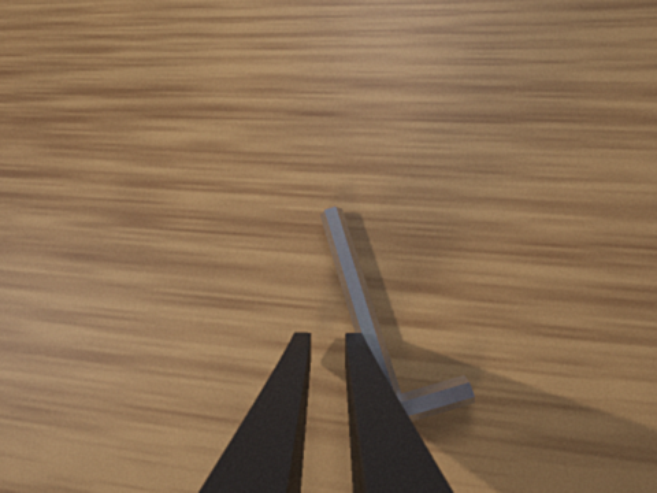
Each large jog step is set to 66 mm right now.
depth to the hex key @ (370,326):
143 mm.
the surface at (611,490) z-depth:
127 mm.
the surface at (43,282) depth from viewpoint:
171 mm.
